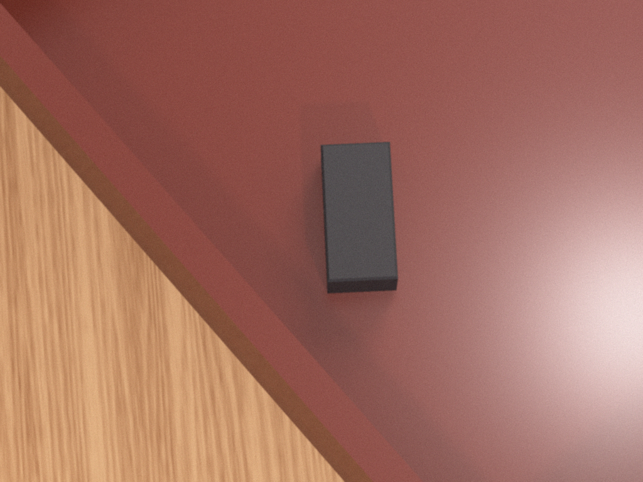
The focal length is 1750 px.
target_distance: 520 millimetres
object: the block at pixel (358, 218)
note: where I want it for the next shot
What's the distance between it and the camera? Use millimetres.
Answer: Approx. 684 millimetres
